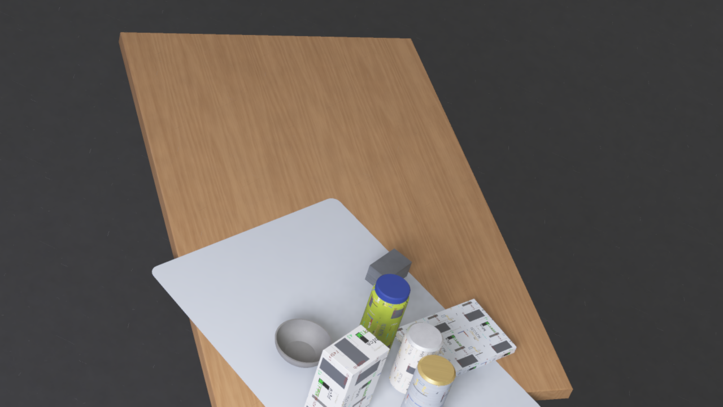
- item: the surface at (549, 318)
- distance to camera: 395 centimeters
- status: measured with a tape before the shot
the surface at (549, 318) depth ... 395 centimeters
